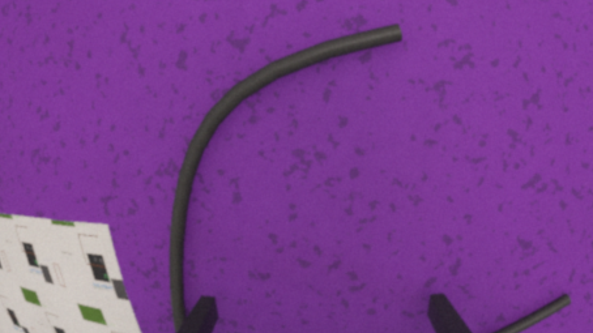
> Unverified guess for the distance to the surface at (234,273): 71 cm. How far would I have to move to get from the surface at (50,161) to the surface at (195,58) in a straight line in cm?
10
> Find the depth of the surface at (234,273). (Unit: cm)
14.4
